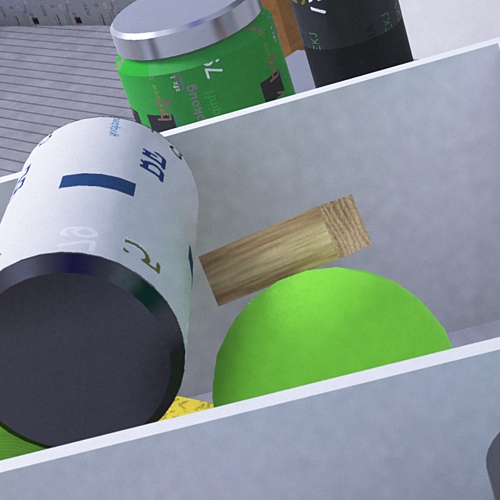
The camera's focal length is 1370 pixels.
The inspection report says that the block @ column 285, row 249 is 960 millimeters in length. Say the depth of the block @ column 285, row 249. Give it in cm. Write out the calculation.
960 millimeters can't be right, so I'll go by the picture.
True span ≈ 5.5 cm
Edge pixels: (208, 281), (361, 219)
Apparent span = √((361 − 208)² + (281 − 219)²) = 165 px
Distance = focal length × true span / apparent span = 1370 × 5.5 / 165 = 45.7 cm
